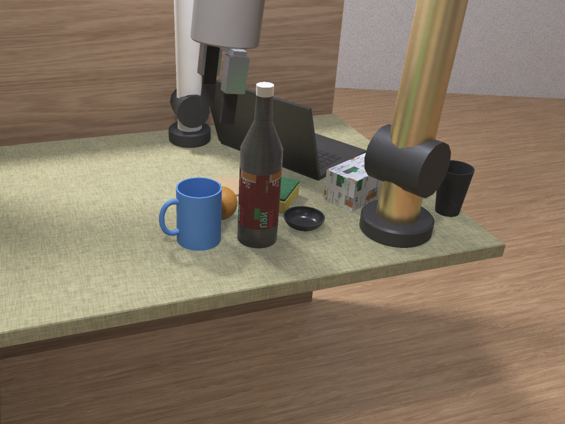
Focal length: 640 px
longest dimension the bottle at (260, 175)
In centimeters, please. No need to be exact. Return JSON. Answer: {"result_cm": 31}
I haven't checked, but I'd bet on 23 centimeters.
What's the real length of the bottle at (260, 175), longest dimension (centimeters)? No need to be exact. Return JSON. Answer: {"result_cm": 31}
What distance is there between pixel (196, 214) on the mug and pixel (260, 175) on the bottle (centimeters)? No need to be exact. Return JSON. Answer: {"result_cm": 13}
